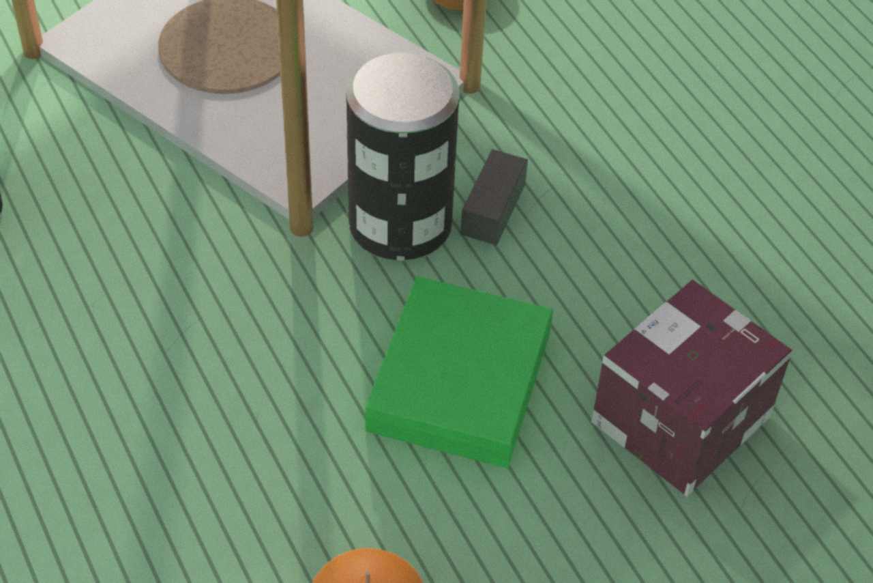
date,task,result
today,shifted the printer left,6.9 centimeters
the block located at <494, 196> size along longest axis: 6.2 centimeters.
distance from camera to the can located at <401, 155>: 92.5 centimeters.
